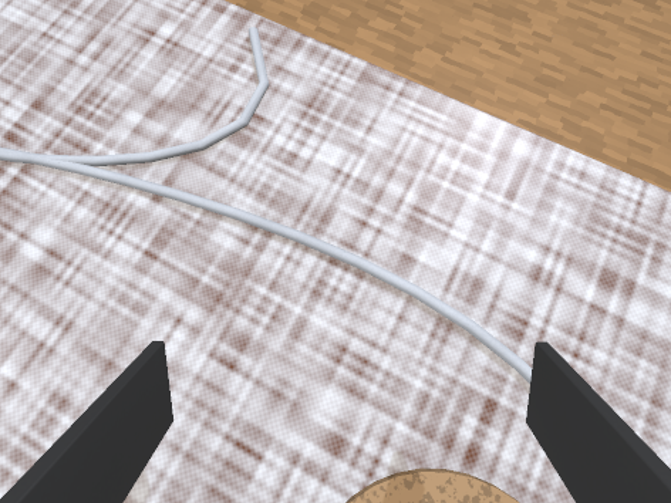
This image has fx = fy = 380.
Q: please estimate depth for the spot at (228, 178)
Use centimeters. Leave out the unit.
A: 17.7
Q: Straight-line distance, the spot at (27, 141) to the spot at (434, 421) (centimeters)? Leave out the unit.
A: 22.3
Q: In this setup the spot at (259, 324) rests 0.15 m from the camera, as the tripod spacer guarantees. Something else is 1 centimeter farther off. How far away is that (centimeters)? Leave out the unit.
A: 16
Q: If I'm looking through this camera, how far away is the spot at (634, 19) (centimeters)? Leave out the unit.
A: 100.1
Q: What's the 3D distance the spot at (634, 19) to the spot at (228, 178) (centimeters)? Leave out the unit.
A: 136.8
